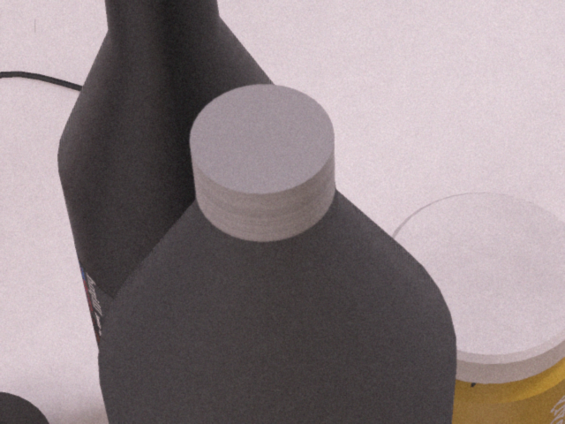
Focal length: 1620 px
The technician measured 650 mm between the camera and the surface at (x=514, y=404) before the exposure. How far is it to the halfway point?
325 mm.
